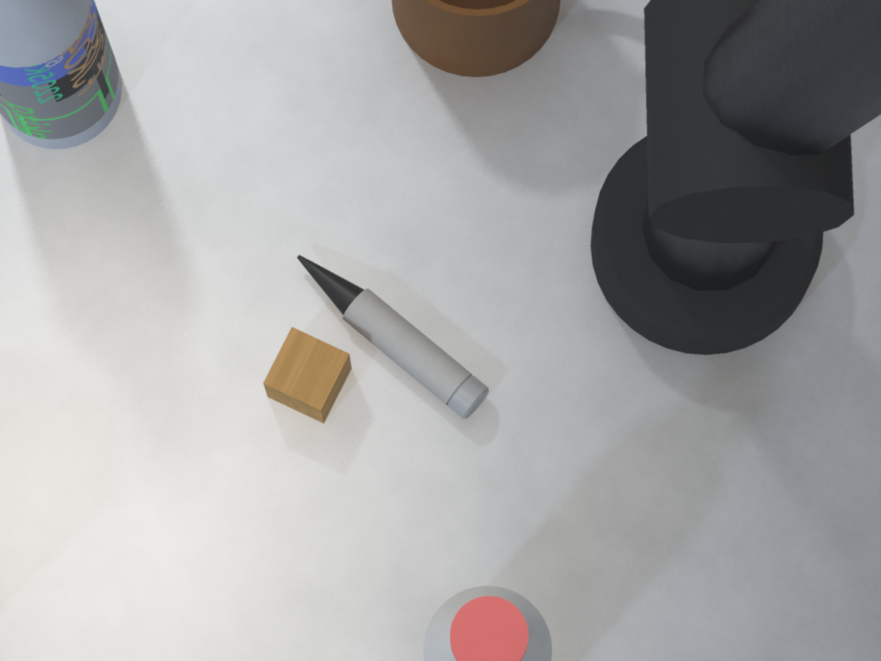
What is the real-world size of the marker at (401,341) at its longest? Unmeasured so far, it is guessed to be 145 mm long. 107 mm.
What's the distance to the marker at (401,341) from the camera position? 1178 mm.
